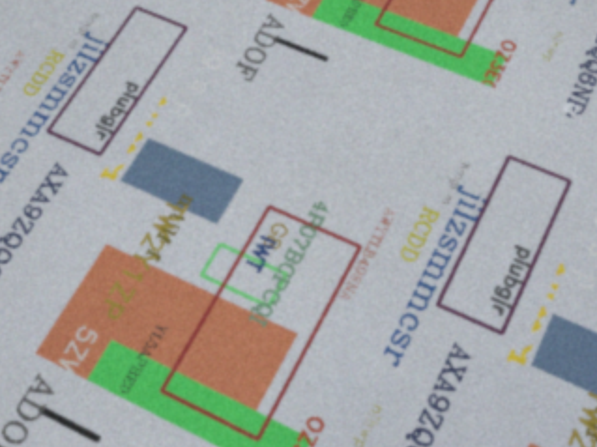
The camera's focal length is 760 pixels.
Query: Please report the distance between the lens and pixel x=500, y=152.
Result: Roughly 15.2 cm.
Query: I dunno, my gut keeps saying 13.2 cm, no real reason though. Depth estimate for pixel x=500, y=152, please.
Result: Estimated at 15.2 cm.
